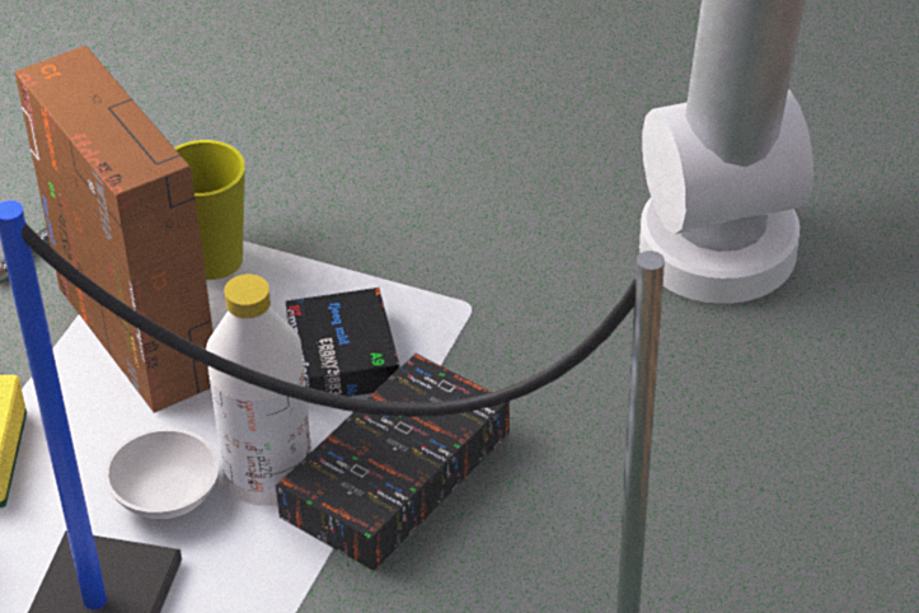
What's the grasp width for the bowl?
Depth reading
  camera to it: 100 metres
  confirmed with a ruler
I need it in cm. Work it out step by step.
100 metres can't be right, so I'll go by the picture.
Depth ≈ 159.3 cm
Endpoints: (104, 473), (216, 473)
Apparent span = 216 − 104 = 112 px
Focal length ≈ 2200 px
True span = depth × apparent span / focal length = 159.3 × 112 / 2200 = 8.1 cm
